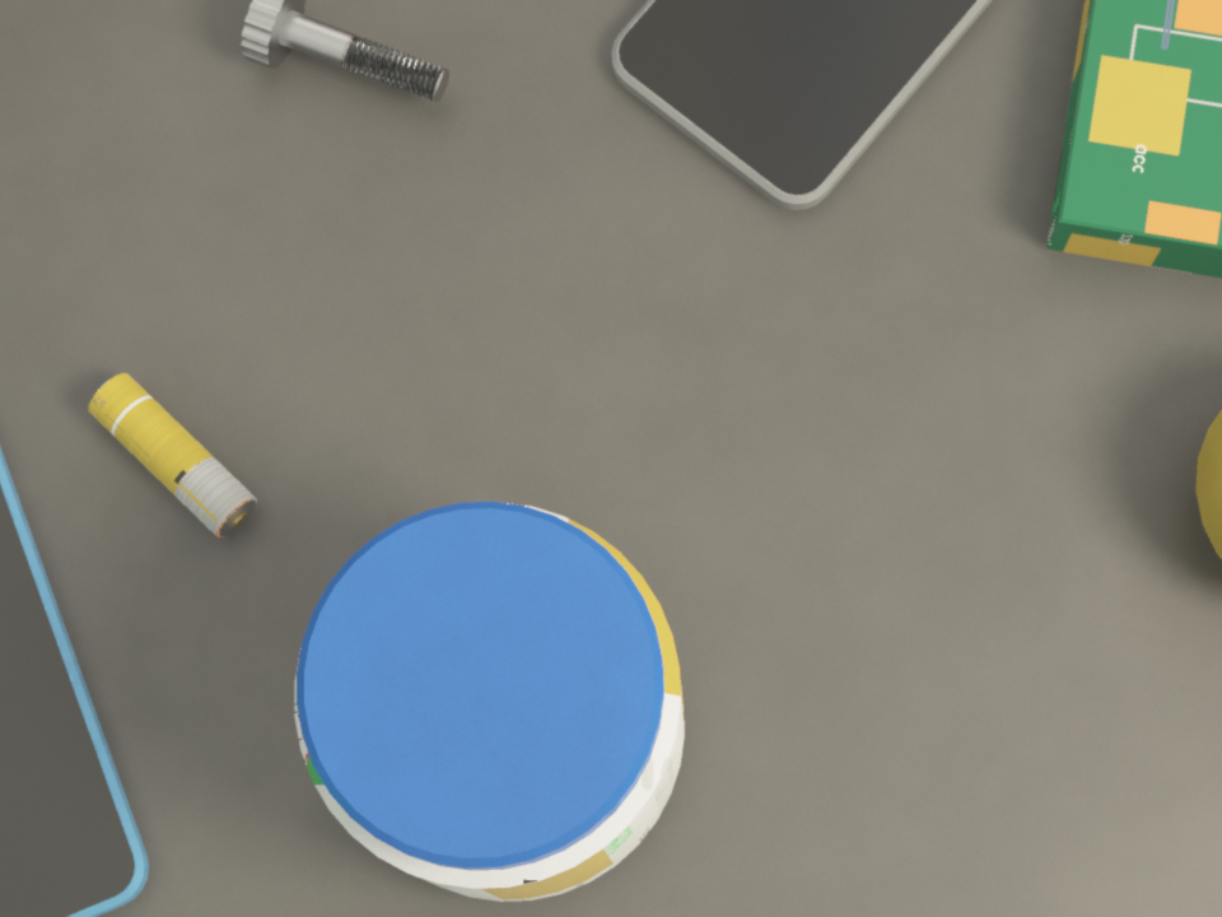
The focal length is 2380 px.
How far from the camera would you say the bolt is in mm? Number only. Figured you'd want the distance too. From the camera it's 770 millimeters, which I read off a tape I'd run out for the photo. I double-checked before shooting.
770
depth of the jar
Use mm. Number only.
626
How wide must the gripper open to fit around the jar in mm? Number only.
111
